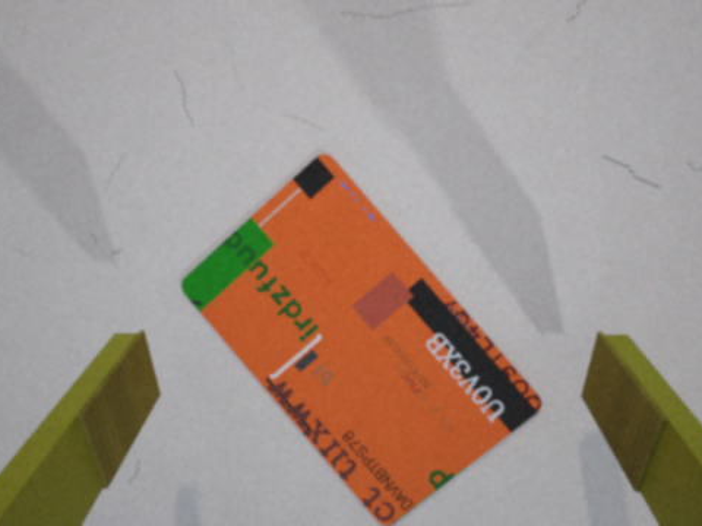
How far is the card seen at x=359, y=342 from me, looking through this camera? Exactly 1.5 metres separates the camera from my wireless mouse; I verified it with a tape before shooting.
0.124 metres.
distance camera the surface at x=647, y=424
0.084 metres.
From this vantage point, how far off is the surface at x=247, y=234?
0.126 metres.
